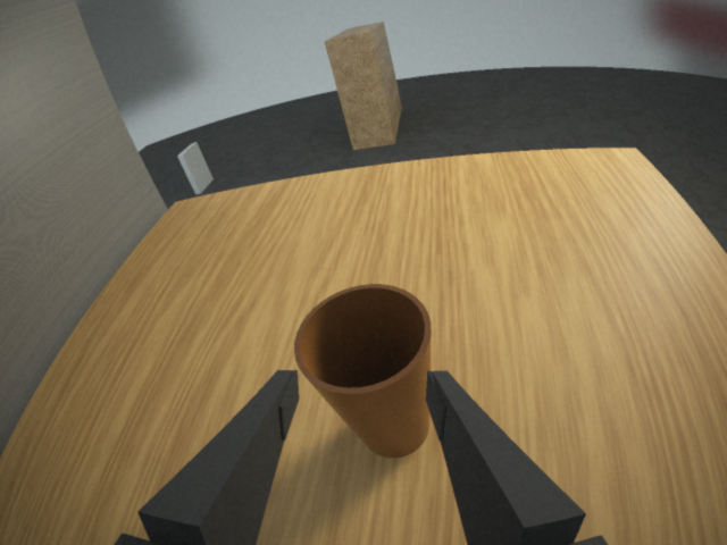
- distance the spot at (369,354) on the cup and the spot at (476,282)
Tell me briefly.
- Somewhere around 14.9 centimeters.
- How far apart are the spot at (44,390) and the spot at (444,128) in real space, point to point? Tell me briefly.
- Looks like 272.2 centimeters.
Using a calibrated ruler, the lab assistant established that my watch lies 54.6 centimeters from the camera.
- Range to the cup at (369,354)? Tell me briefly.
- 23.2 centimeters.
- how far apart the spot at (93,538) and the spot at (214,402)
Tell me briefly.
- Somewhere around 17.3 centimeters.
